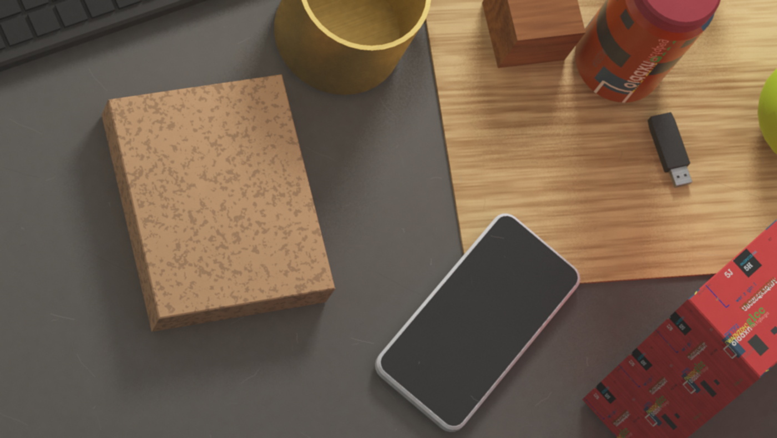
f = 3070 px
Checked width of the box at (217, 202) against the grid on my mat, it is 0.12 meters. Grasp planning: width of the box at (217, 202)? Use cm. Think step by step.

Actual size = 12.0 cm (given)
So the width is 12.0 cm.
